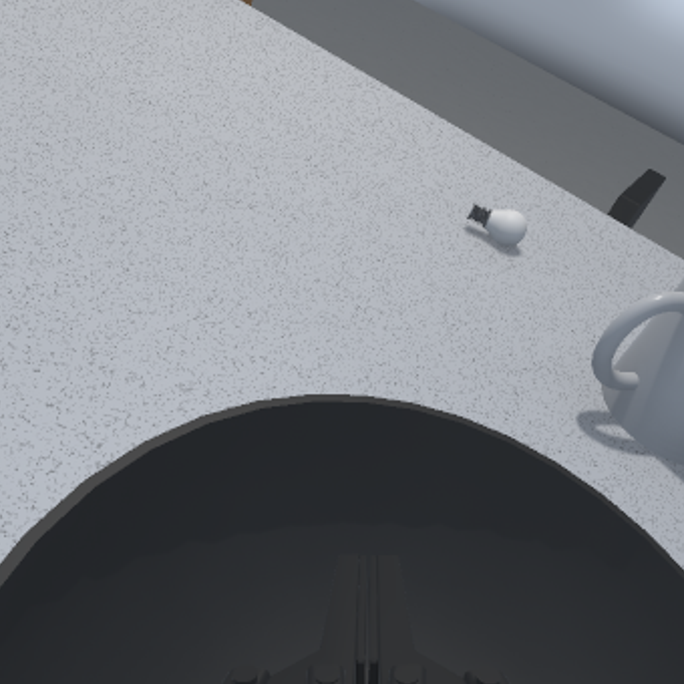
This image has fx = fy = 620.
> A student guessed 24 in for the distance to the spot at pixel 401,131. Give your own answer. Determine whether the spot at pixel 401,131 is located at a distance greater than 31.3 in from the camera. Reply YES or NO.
NO.
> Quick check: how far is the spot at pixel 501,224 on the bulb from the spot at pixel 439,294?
Around 3.9 in, point to point.
